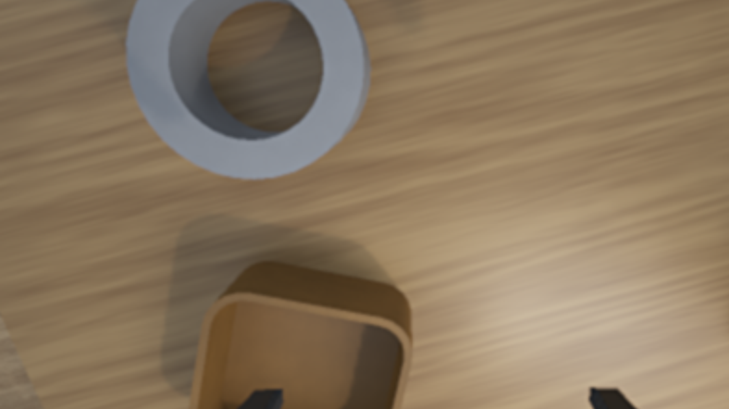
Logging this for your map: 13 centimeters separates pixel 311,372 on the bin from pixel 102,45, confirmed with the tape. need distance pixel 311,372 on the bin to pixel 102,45 13 centimeters
